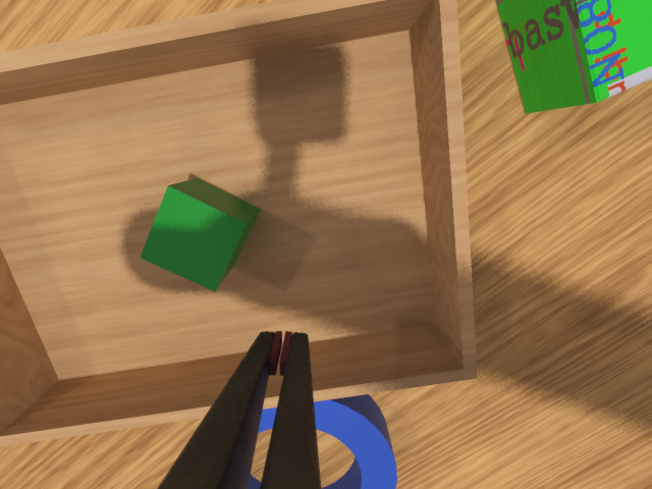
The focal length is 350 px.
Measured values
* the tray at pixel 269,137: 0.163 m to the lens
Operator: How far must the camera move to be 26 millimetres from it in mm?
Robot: 137
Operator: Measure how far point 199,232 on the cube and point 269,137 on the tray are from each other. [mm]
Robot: 57
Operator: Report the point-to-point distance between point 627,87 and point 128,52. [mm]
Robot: 172
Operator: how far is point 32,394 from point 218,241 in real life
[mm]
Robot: 141
